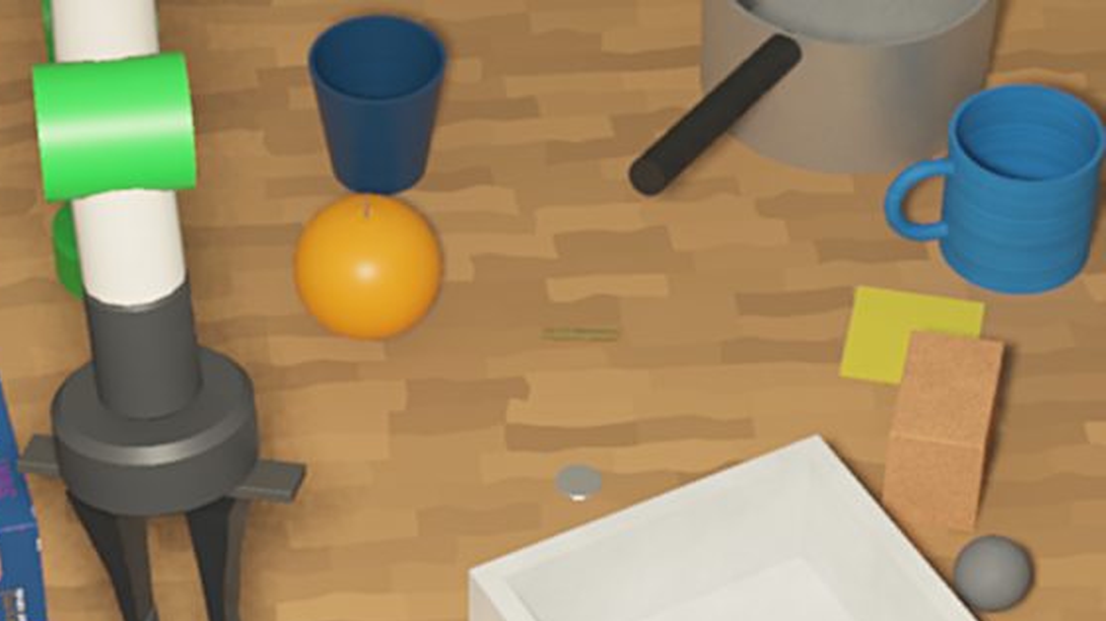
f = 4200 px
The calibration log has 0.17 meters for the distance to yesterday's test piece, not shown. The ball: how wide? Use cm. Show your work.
Distance ≈ 212.4 cm
Endpoints: (965, 546), (1019, 600)
Span in the image = √((1019 − 965)² + (600 − 546)²) = 76 px
Physical span = distance × span in the image / focal length = 212.4 × 76 / 4200 = 3.8 cm
